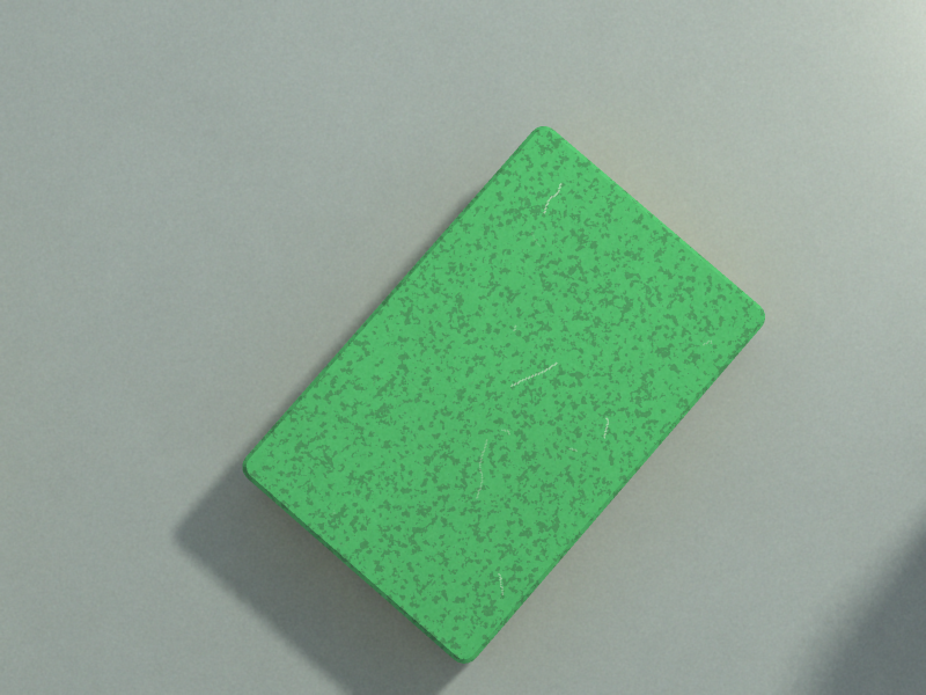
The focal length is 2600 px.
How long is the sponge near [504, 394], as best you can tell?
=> roughly 110 millimeters
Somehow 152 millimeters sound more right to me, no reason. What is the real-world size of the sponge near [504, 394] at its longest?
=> roughly 110 millimeters
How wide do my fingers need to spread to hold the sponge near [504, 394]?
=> roughly 71 millimeters
